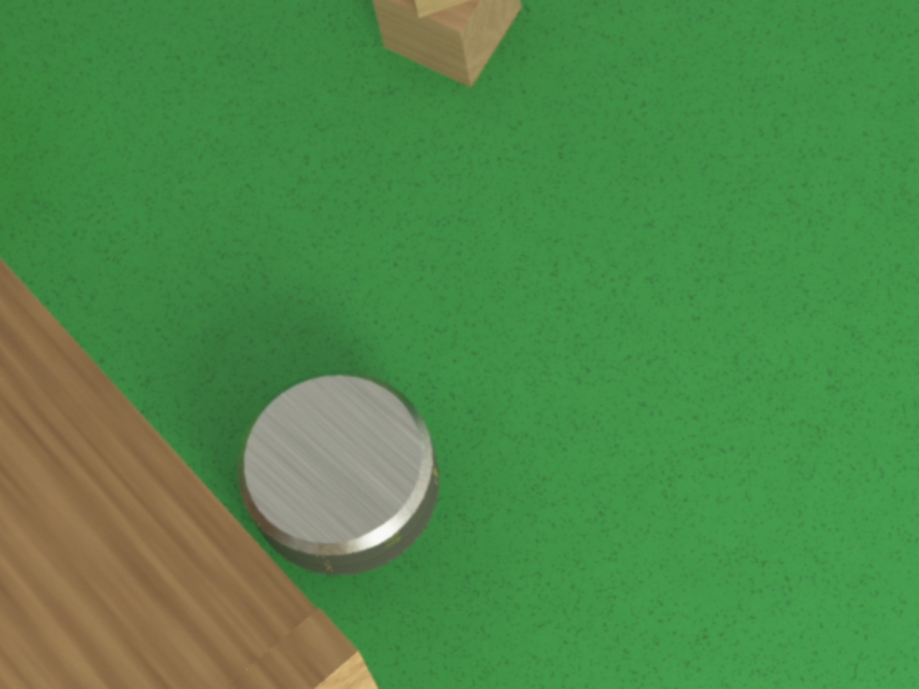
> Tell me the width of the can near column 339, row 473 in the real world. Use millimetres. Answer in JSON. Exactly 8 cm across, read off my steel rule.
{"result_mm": 80}
